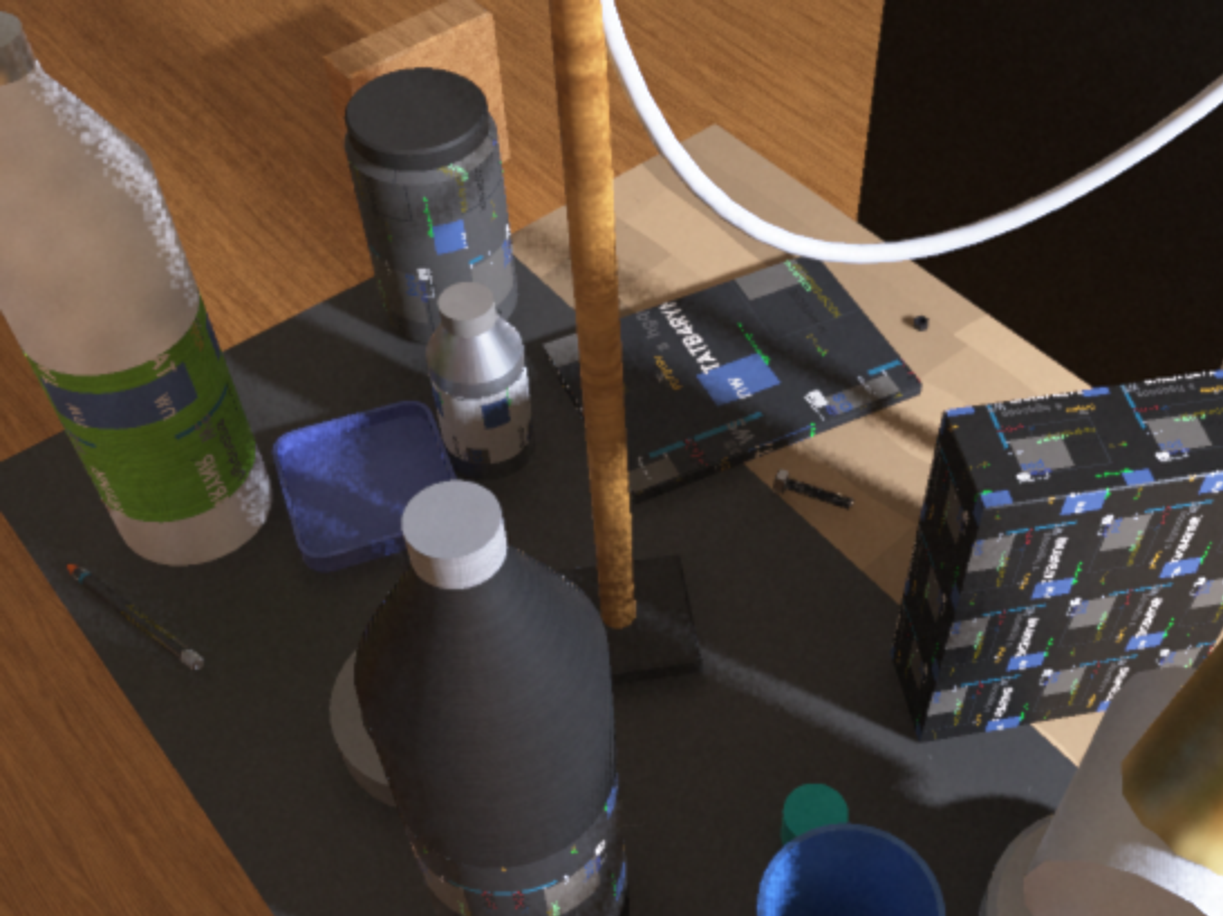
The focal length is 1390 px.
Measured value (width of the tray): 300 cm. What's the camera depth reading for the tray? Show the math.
300 cm can't be right, so I'll go by the picture.
Physical size: about 9.7 cm
Edges: (287, 508), (449, 462)
Apparent size = sqrt((449 - 287)^2 + (508 - 462)^2) = 168 px
Distance = focal length * physical size / apparent size = 1390 * 9.7 / 168 = 80.3 cm
